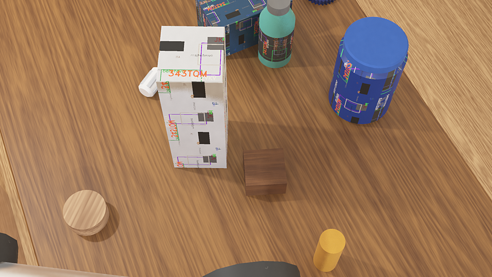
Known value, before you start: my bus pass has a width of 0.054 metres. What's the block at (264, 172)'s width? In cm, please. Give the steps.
Depth ≈ 76.6 cm
Endpoints: (243, 173), (285, 170)
Span in pixels = √((285 − 243)² + (173 − 170)²) = 42 px
Focal length ≈ 620 px
Physical span = depth × span in pixels ÷ focal length = 76.6 × 42 ÷ 620 = 5.2 cm
